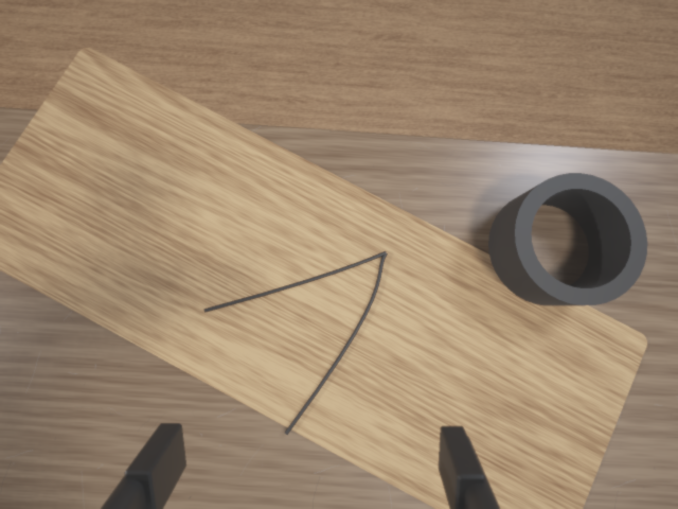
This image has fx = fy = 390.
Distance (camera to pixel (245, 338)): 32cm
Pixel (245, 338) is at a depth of 32cm.
